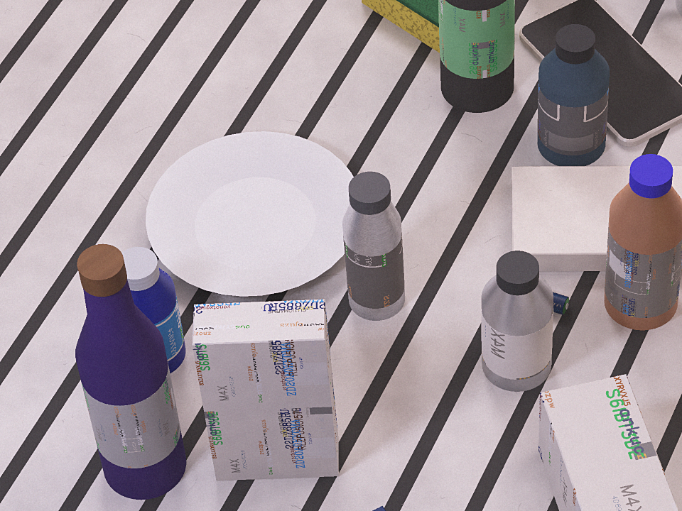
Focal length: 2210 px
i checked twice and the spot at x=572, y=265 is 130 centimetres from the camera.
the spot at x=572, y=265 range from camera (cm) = 130
